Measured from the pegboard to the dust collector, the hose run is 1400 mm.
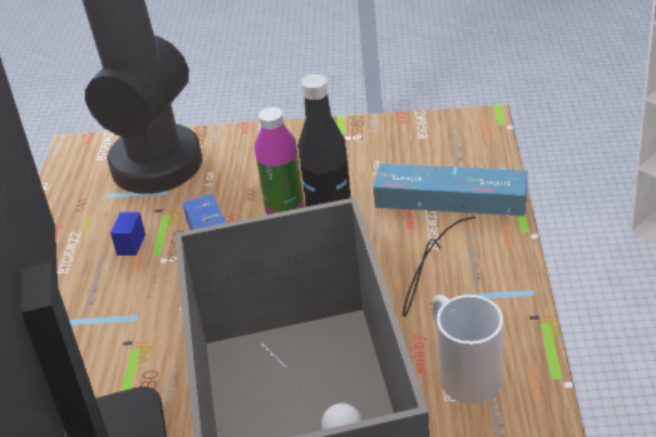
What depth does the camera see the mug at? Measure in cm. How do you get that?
True size ~ 11.4 cm
Opposite edges: (467, 295), (467, 403)
Size in pixels = 403 - 295 = 108 px
Focal length ~ 1010 px
Distance = focal length * true size / size in pixels = 1010 * 11.4 / 108 = 106.6 cm
